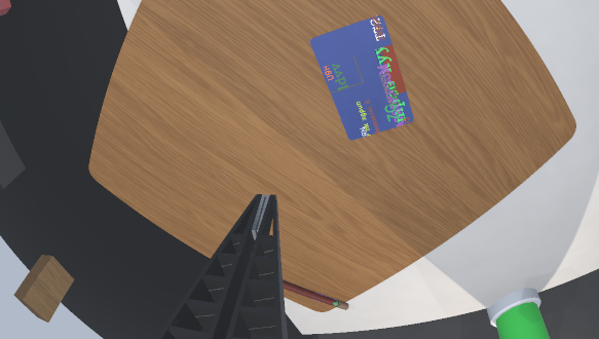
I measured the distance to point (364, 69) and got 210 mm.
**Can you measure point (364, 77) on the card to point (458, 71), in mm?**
75 mm

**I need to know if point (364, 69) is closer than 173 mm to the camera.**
no

